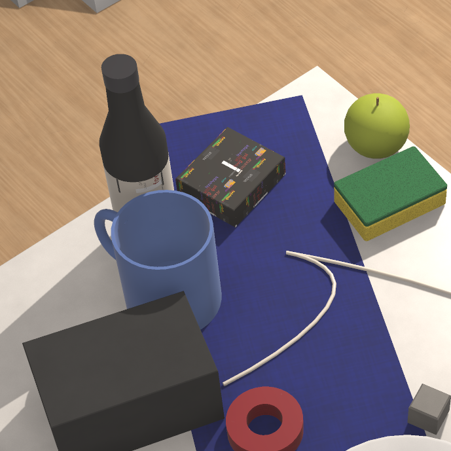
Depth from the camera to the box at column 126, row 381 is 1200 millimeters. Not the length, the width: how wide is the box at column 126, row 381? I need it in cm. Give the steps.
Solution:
Depth: about 120.0 cm, as given
Edges: (44, 408), (209, 353)
Apparent size = sqrt((209 - 44)^2 + (408 - 353)^2) = 174 px
Focal length: about 1380 px
Real size = depth * apparent size / focal length = 120.0 * 174 / 1380 = 15.1 cm
